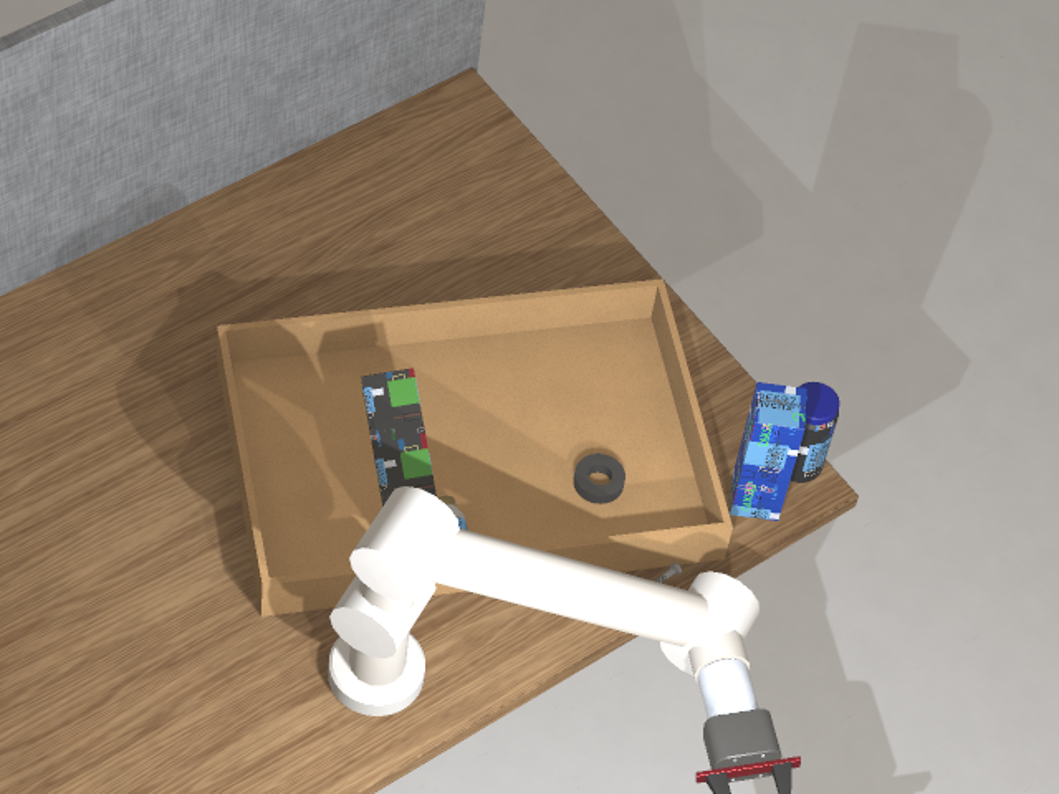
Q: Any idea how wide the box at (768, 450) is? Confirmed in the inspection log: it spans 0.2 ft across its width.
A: 0.2 ft
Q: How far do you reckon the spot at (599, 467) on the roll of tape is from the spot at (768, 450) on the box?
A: 0.7 ft
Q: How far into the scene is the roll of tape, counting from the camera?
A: 11 ft
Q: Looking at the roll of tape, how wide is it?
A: 0.2 ft
